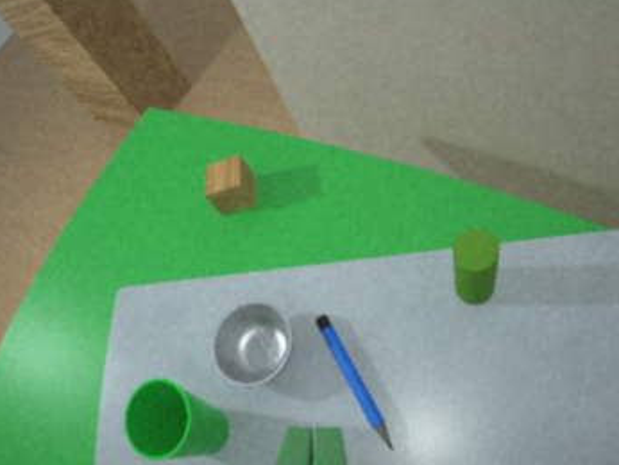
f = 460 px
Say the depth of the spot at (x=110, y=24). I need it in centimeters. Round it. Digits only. 142
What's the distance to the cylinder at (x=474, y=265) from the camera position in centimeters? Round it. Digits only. 34
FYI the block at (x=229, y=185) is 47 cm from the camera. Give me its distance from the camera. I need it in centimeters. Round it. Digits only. 47
